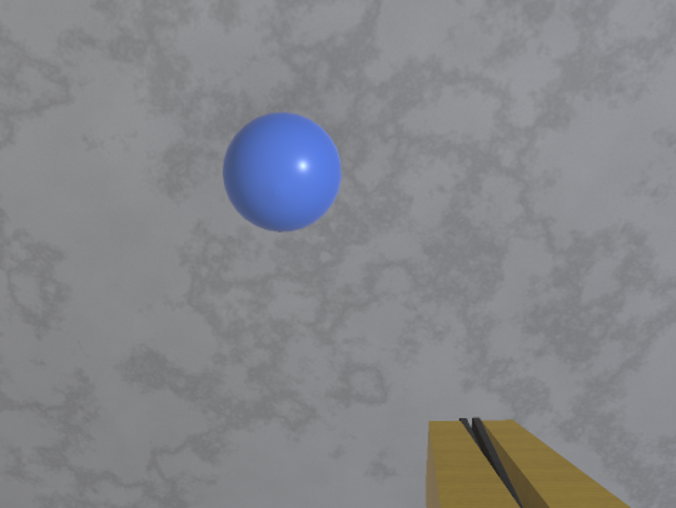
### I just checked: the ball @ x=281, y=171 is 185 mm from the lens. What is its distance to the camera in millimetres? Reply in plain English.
It's 185 mm away.

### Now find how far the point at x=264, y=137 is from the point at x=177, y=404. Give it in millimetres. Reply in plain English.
It comes to 129 mm.

